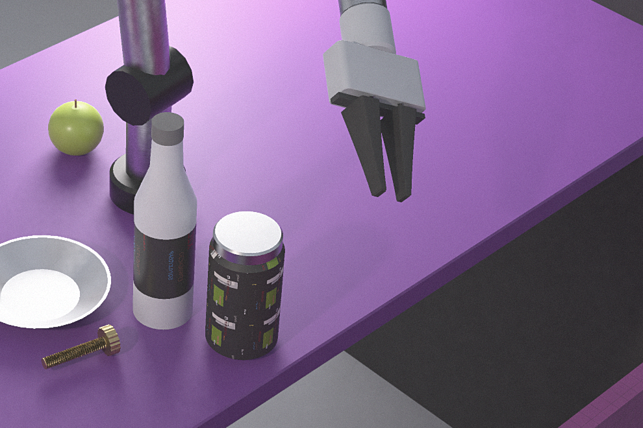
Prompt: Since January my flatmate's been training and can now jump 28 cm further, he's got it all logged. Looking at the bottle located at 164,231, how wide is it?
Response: The bottle located at 164,231: about 6 cm.

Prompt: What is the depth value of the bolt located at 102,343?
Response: Somewhere near 167 cm.

